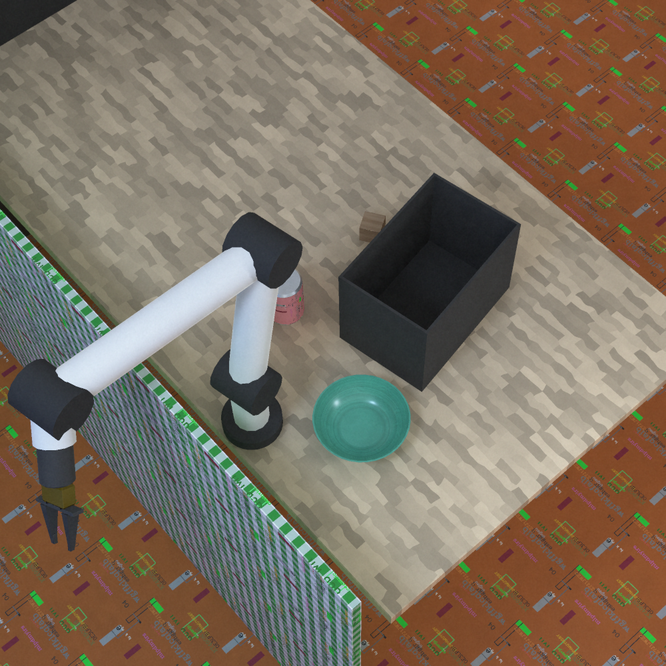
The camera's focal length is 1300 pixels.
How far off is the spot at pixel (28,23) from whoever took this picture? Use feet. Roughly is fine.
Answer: 10 ft
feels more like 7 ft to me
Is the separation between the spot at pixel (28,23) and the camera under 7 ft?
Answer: no
